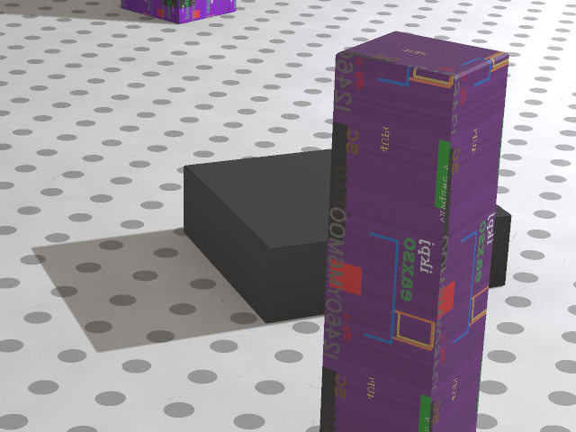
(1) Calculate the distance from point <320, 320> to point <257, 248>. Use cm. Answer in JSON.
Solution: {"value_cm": 4.8}
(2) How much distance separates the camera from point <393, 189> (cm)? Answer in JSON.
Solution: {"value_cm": 44.2}
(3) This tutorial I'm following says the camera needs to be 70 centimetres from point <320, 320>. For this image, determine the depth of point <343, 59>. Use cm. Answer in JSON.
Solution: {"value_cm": 43.9}
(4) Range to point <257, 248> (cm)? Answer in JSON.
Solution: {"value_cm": 69.6}
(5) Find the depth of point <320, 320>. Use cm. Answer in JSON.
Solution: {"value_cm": 70.5}
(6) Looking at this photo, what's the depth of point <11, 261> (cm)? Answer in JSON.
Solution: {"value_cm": 76}
